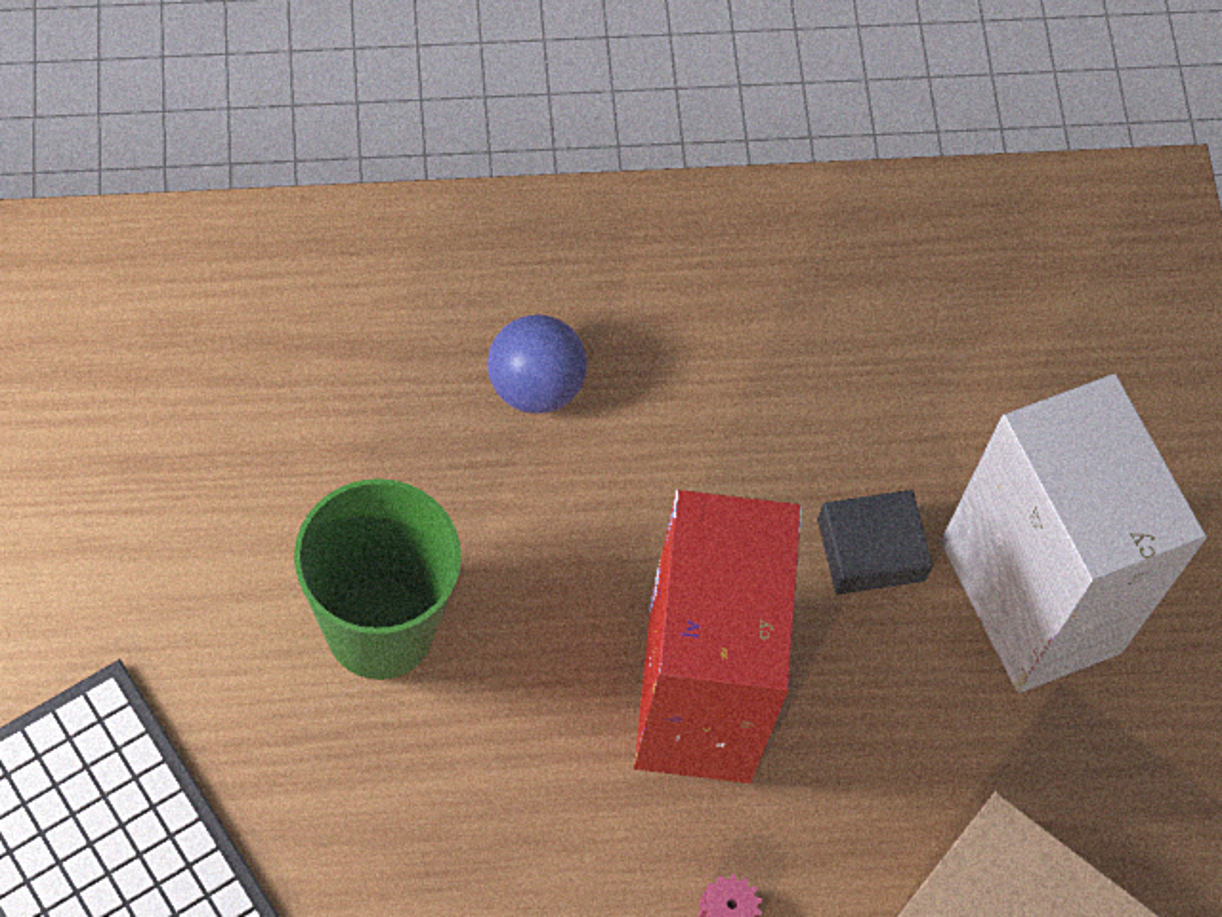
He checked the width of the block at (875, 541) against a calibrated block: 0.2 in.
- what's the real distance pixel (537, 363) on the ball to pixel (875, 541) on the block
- ~0.7 ft
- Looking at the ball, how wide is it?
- ~0.2 ft
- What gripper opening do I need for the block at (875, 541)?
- About 0.2 ft, going by the photo. Is 0.2 in a typo?
